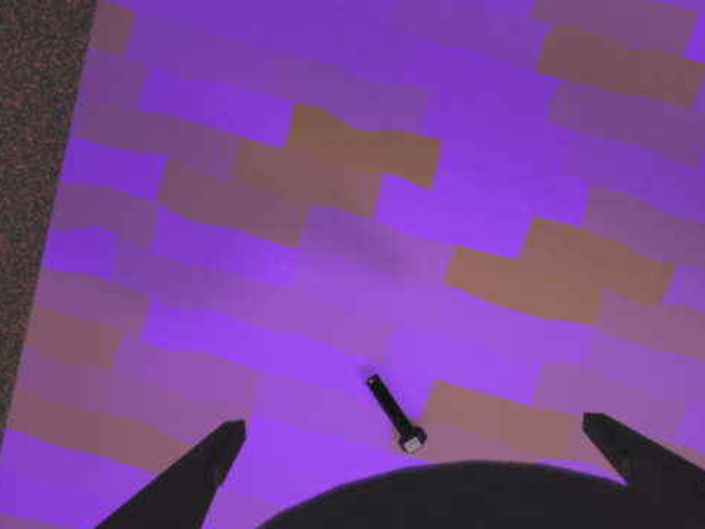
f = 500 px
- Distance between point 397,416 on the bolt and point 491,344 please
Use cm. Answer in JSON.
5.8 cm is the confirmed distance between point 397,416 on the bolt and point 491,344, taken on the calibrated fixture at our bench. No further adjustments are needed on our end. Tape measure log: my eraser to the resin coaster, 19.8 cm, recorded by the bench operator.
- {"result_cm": 5.8}
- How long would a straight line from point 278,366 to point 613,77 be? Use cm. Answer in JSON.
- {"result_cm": 21.3}
